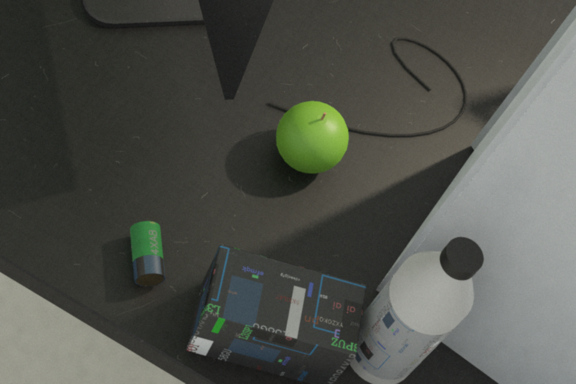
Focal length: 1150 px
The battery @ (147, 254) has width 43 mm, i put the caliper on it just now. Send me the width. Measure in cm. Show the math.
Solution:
Real size: about 4.3 cm (given)
No estimate is needed, so the answer is 4.3 cm.
